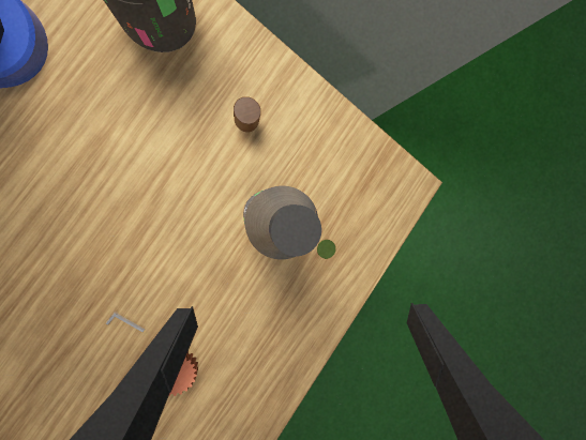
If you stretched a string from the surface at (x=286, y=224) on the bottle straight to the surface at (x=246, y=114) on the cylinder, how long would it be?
Roughly 17.1 cm

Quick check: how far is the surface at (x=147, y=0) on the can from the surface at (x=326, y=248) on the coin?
Roughly 28.7 cm

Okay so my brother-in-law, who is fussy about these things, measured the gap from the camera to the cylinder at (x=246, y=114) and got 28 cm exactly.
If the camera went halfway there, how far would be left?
14 cm

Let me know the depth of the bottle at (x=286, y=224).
Roughly 15.6 cm

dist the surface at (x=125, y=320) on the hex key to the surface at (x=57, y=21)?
Roughly 30.8 cm

